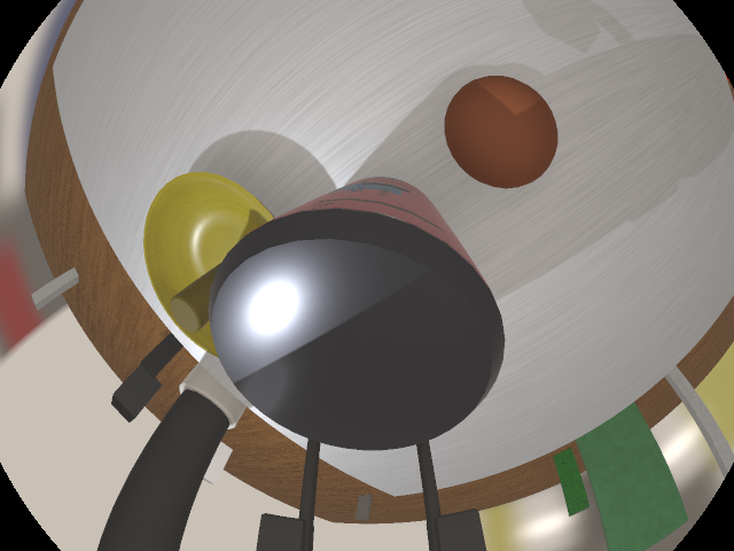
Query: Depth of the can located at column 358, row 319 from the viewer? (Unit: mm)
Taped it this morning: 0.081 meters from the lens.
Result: It's 81 millimetres, as stated.
